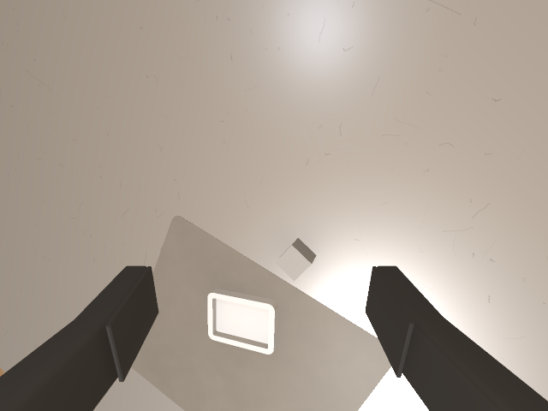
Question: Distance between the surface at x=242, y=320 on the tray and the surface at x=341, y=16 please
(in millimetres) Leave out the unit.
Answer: 361

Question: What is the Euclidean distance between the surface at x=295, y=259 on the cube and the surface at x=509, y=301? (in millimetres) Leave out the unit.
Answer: 204

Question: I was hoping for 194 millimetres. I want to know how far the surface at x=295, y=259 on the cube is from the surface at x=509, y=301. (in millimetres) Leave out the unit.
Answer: 204

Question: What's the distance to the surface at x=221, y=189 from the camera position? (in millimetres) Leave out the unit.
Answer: 337

